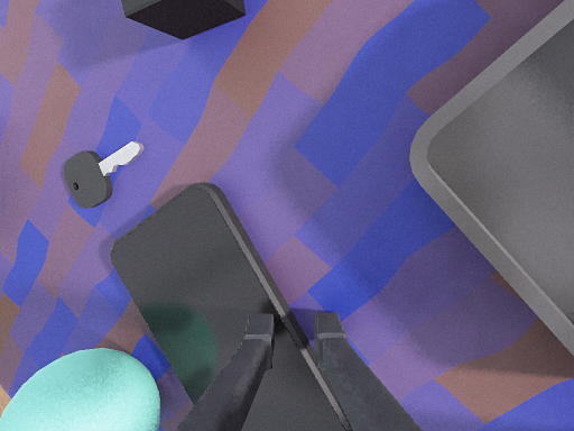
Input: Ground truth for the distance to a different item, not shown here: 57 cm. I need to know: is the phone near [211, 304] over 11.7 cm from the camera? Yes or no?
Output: yes
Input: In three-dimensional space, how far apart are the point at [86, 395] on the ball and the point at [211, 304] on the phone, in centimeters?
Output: 6.2
